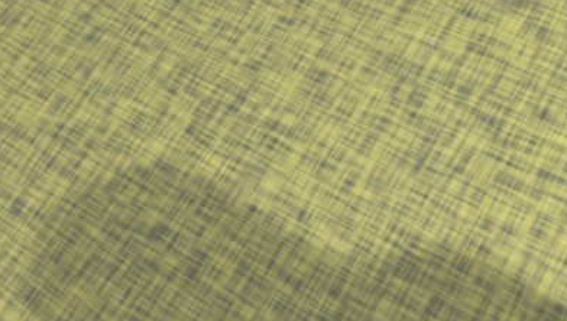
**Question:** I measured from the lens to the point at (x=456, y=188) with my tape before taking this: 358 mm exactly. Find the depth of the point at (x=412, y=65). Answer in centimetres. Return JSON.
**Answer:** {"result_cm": 38.7}

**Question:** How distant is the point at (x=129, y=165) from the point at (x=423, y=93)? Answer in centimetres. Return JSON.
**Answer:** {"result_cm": 15.5}

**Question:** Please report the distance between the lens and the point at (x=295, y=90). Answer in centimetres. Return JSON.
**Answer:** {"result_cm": 39.7}

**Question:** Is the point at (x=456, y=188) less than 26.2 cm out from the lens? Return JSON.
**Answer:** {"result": false}

